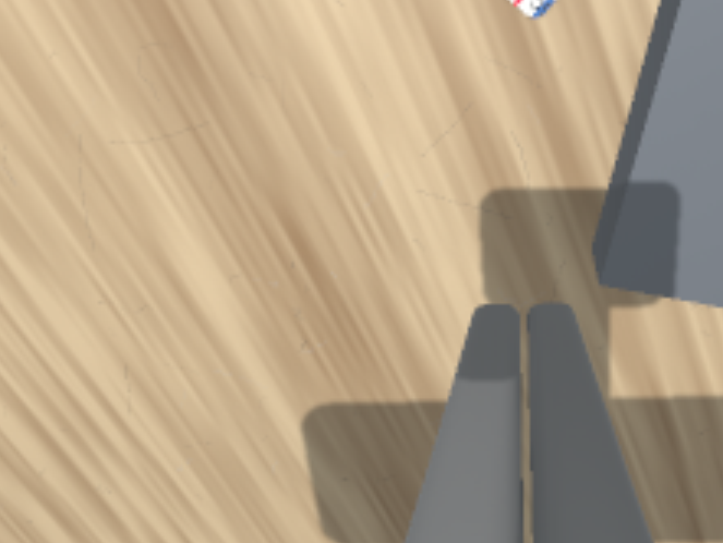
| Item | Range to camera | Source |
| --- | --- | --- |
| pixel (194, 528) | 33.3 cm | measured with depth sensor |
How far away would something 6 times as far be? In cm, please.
199.8 cm.
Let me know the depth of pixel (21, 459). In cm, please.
About 32.9 cm.
